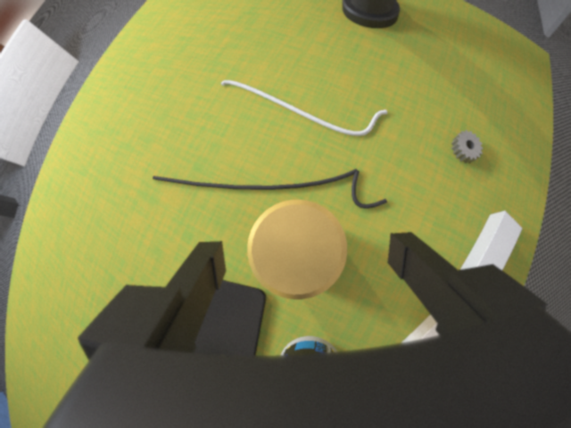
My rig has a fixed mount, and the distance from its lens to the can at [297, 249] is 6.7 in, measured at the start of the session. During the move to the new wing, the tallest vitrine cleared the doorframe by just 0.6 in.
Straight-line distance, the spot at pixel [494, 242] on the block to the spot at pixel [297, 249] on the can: 8.9 in.
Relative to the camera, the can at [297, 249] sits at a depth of 6.7 in.
